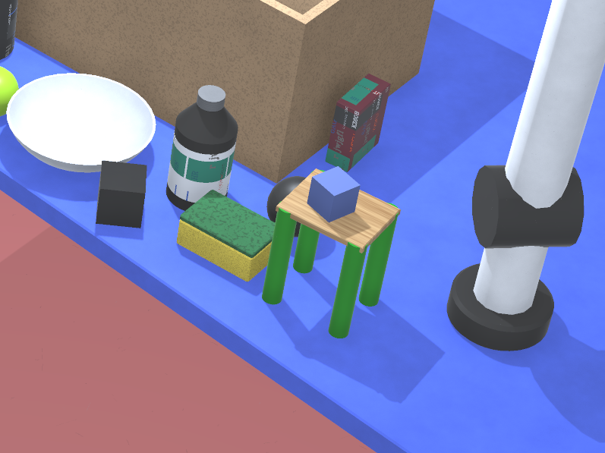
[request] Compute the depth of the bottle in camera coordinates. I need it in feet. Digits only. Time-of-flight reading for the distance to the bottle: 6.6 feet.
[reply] 6.6
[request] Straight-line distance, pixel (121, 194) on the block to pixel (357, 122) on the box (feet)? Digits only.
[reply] 0.7
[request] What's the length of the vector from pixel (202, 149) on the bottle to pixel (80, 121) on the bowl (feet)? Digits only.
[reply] 0.5
